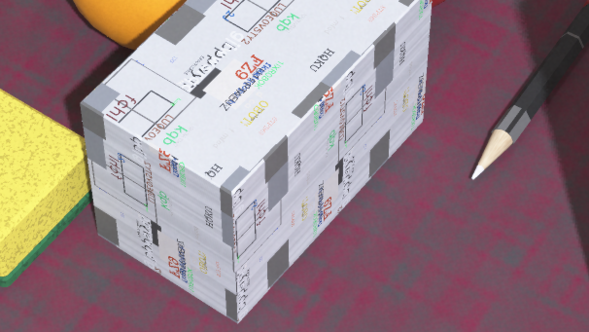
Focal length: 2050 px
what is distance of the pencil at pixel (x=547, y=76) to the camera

31.3 in

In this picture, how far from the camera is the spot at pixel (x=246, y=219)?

27.4 in

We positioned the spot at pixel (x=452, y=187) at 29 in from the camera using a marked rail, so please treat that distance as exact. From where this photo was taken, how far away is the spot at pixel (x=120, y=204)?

27.4 in

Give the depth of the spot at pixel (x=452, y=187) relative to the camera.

29 in

